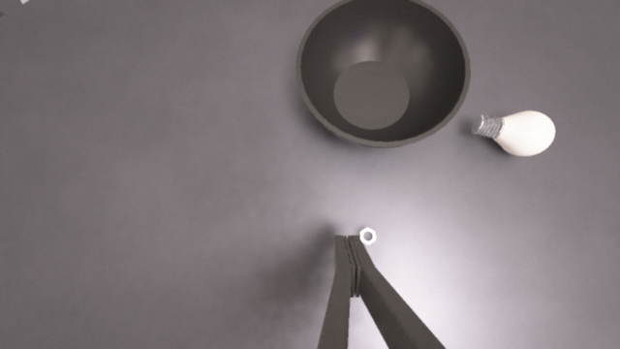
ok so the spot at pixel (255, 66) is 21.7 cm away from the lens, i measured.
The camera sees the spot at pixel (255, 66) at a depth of 21.7 cm.
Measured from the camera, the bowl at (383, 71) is 20.7 cm away.
